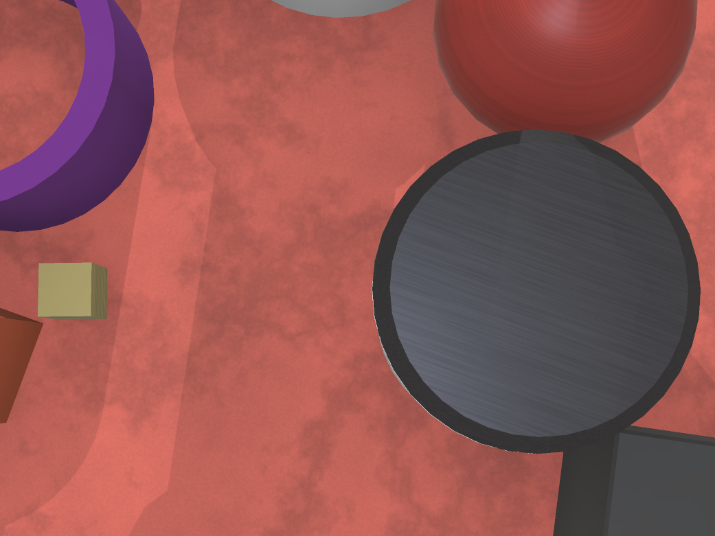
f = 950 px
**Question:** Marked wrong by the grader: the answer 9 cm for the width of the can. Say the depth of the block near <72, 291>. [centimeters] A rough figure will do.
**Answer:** 31

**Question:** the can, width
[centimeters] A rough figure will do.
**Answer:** 7

